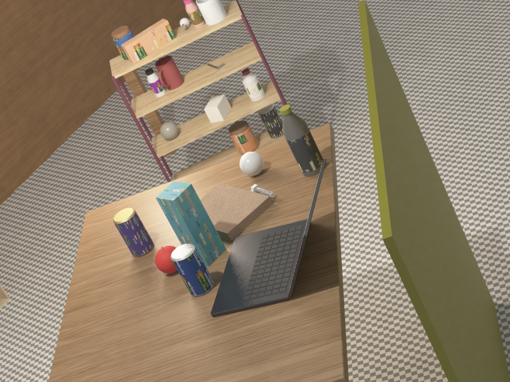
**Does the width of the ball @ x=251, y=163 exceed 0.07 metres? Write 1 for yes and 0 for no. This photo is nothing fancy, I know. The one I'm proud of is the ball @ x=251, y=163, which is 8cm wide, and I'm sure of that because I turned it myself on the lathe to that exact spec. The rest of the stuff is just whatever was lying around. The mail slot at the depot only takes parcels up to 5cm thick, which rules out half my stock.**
1

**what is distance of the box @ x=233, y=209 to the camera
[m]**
~4.6 metres

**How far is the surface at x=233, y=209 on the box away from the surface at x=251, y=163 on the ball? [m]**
~0.21 metres

